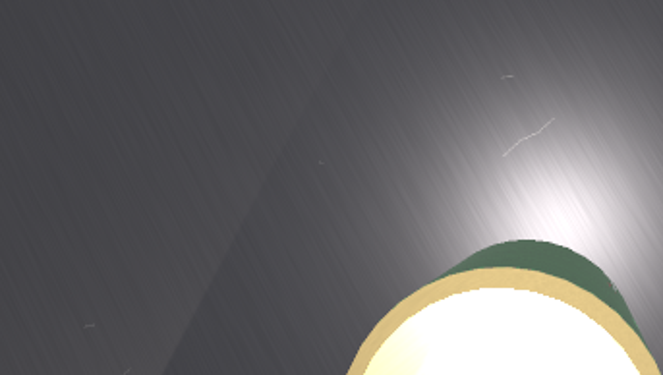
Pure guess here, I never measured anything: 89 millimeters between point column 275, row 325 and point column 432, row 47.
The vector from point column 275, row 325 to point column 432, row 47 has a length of 114 millimeters.
